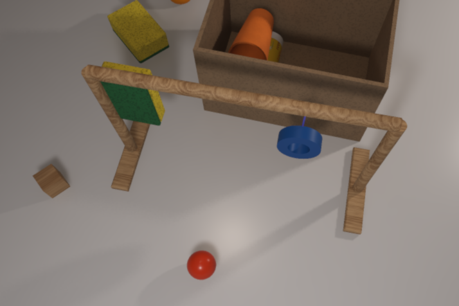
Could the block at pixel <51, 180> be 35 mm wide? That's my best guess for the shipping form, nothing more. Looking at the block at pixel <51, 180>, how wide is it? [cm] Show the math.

Depth ≈ 69.5 cm
Opposite edges: (41, 187), (61, 174)
Size in pixels = √((61 - 41)² + (187 - 174)²) = 24 px
Focal length ≈ 410 px
True size = depth × size in pixels / focal length = 69.5 × 24 / 410 = 4.1 cm
